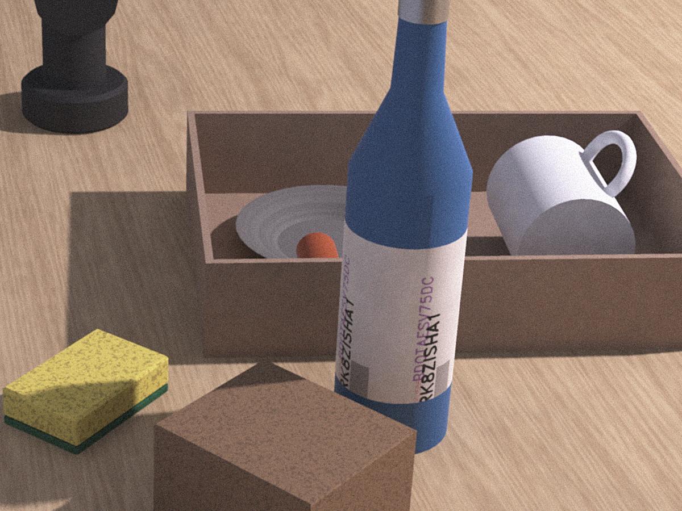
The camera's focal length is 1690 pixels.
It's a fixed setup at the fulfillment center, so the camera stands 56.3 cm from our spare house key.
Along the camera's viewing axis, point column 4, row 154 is 144.8 cm out.
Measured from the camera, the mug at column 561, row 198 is 122.5 cm away.
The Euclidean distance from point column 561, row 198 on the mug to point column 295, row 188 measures 24.5 cm.
